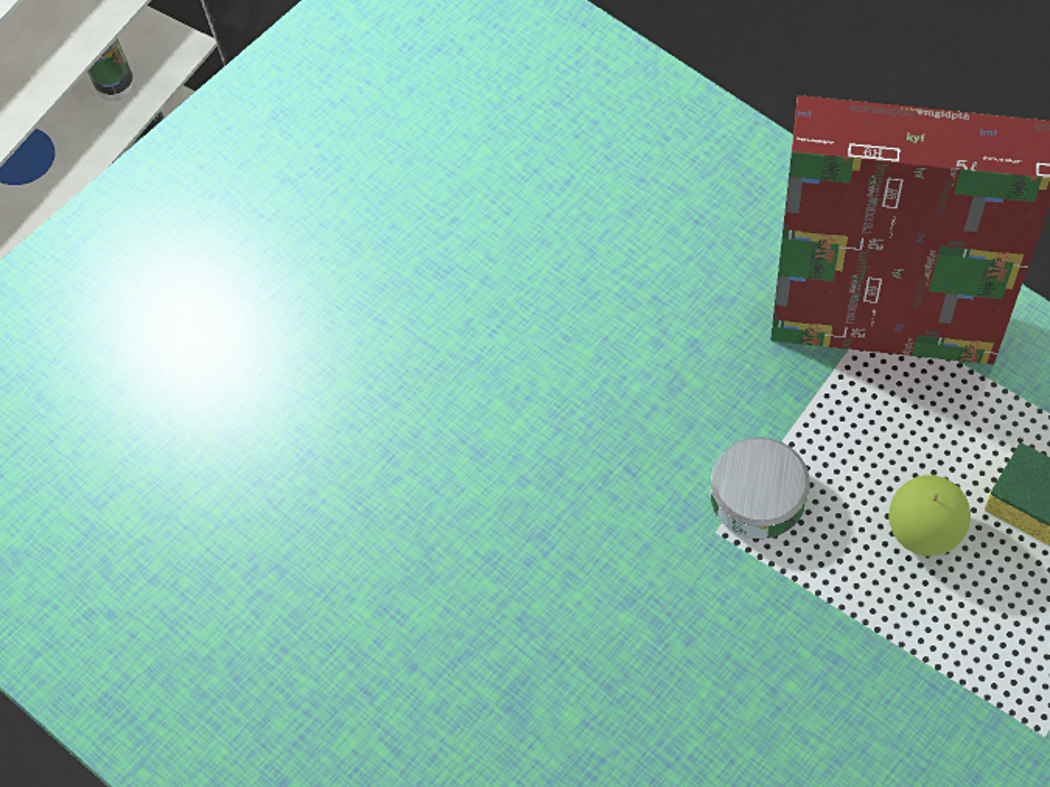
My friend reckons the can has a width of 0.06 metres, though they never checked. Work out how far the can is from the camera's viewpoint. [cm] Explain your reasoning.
Real span ≈ 8.3 cm
Opposite edges: (711, 487), (808, 487)
Span in pixels = 808 - 711 = 97 px
Focal length ≈ 1740 px
Distance from the camera = focal length × real span / span in pixels = 1740 × 8.3 / 97 = 148.9 cm
